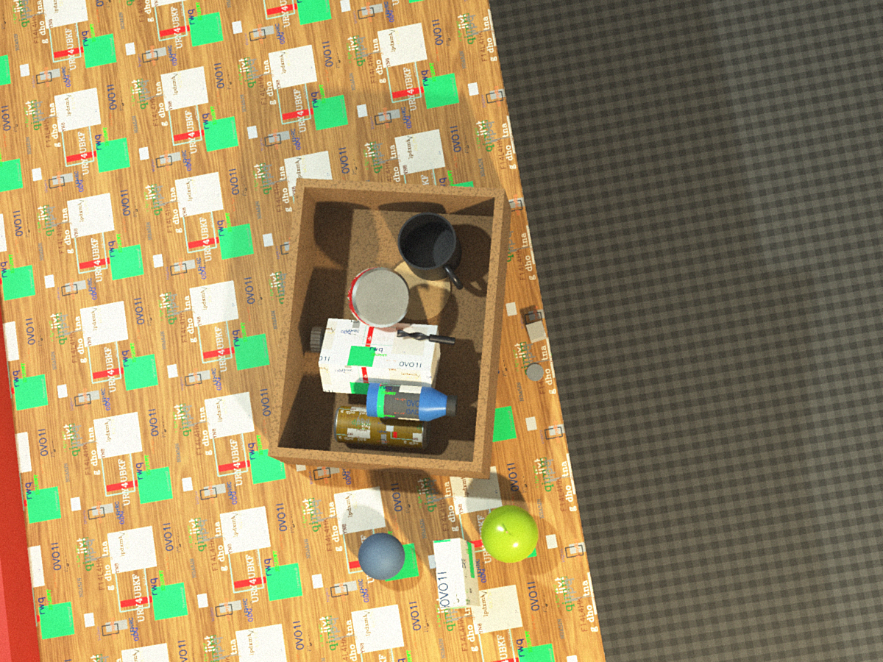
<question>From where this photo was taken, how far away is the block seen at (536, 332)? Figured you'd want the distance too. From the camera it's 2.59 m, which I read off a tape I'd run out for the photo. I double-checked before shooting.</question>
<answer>2.59 m.</answer>
